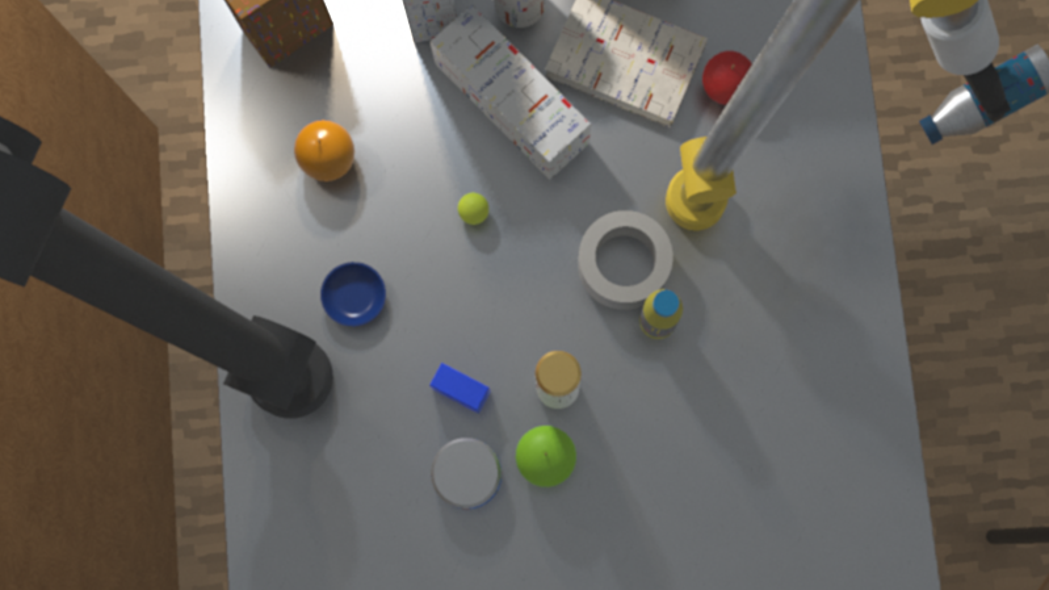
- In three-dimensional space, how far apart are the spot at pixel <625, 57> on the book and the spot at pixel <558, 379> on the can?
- around 0.45 m
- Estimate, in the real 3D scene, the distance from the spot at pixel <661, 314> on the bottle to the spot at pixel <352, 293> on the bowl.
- around 0.4 m
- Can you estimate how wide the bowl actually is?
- around 0.08 m
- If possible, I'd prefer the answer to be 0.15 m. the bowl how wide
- around 0.08 m
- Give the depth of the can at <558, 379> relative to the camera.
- around 1.45 m
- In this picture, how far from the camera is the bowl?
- around 1.6 m
